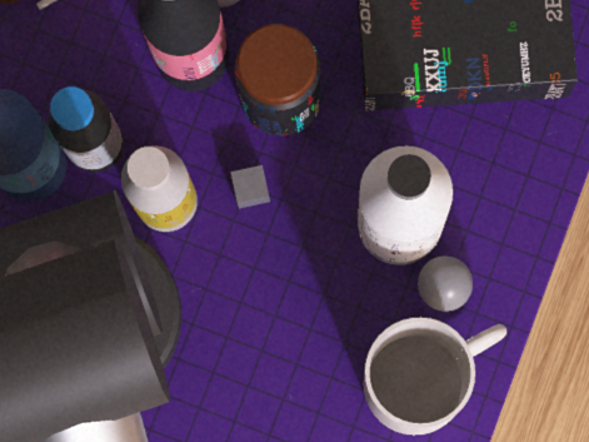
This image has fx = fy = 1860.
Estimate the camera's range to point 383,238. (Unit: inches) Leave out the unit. 53.7
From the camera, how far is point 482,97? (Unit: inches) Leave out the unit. 57.9
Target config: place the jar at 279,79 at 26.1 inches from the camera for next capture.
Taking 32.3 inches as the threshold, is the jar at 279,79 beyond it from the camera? Yes.
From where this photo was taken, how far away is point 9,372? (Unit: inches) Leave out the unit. 42.6
